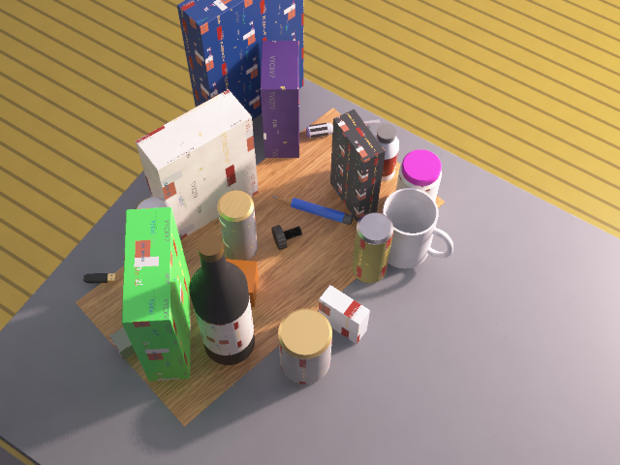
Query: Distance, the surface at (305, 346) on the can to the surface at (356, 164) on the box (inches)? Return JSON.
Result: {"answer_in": 11.2}
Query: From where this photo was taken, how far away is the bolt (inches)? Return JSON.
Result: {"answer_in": 52.1}
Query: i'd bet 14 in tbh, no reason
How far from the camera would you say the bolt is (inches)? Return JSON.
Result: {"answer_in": 52.1}
